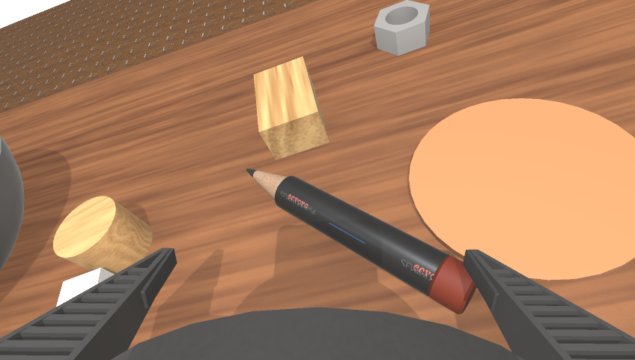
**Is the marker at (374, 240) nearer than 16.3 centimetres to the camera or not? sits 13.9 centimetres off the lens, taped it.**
Yep.

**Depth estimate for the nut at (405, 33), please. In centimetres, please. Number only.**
22.2

